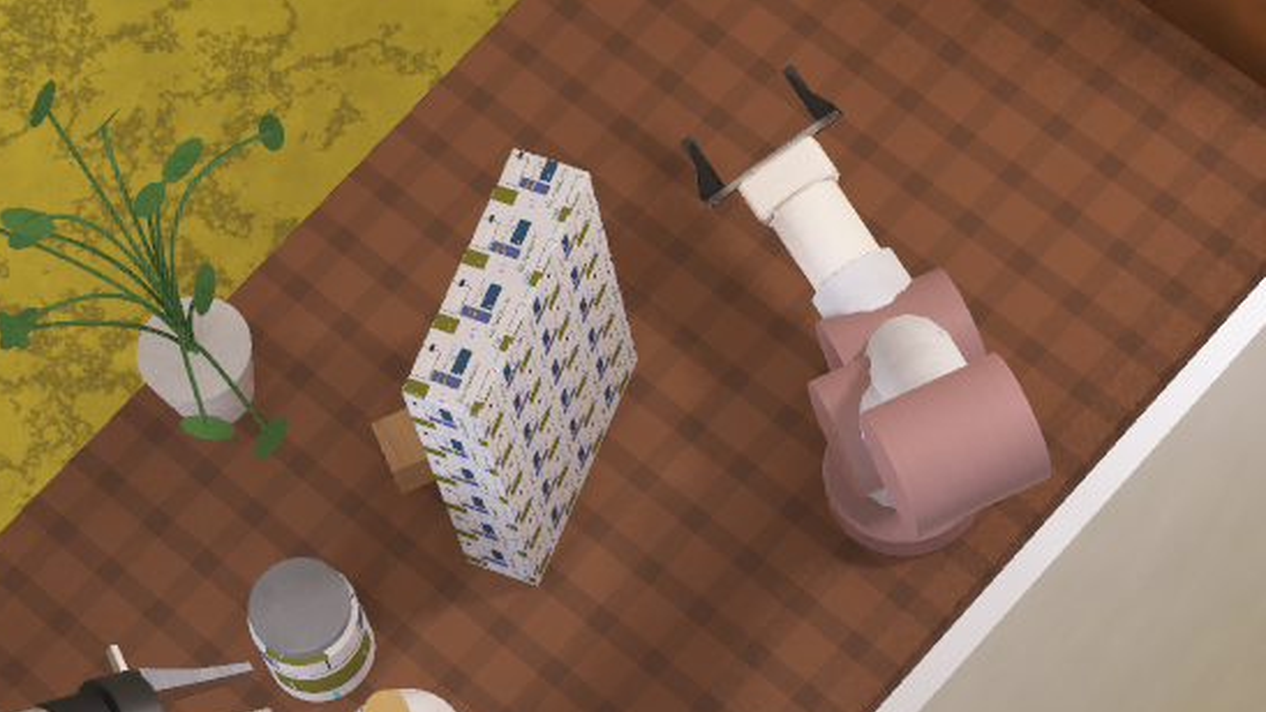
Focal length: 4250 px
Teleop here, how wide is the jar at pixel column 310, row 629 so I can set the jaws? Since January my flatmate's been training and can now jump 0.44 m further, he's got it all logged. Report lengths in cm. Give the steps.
Distance from the camera: about 312.7 cm
Opposite edges: (261, 653), (358, 604)
Size in pixels = sqrt((358 - 261)^2 + (653 - 604)^2) = 109 px
Actual size = distance from the camera * size in pixels / focal length = 312.7 * 109 / 4250 = 8.0 cm
